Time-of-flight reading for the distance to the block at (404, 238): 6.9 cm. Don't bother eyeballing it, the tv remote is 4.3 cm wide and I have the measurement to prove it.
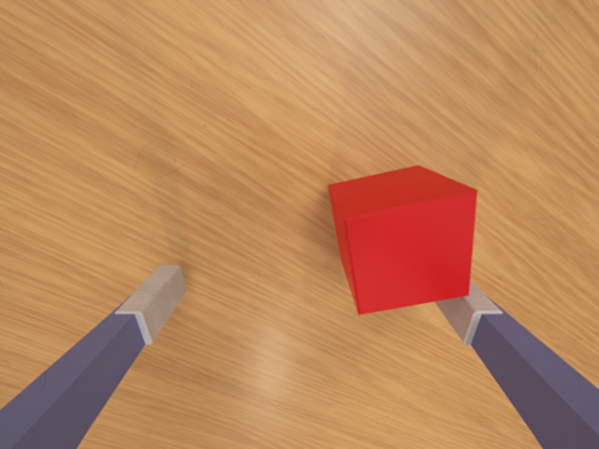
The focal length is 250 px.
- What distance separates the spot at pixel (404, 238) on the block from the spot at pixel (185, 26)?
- 9.2 cm
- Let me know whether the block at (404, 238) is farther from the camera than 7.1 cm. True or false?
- False
